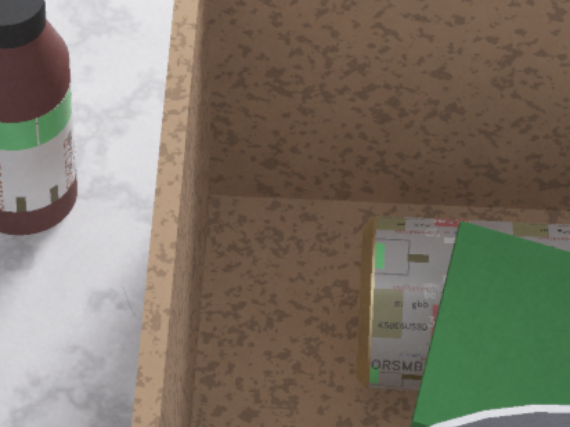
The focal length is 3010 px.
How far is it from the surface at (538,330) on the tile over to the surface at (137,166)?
about 8.6 in
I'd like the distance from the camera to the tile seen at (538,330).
about 43.1 in
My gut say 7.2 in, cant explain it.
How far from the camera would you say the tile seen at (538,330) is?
about 43.1 in
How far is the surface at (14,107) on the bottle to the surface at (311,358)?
about 6 in
